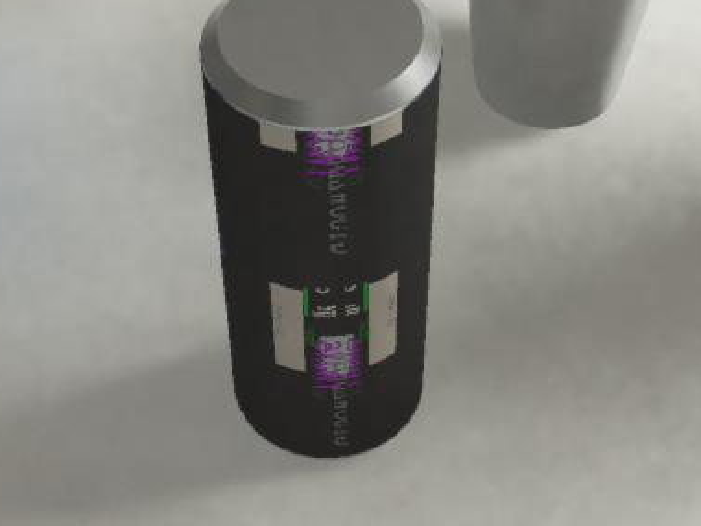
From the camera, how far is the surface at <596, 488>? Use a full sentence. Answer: The depth of the surface at <596, 488> is 0.422 m.
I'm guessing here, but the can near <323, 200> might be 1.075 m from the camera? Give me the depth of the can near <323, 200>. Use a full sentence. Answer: The range from the camera to the can near <323, 200> is 0.344 m.
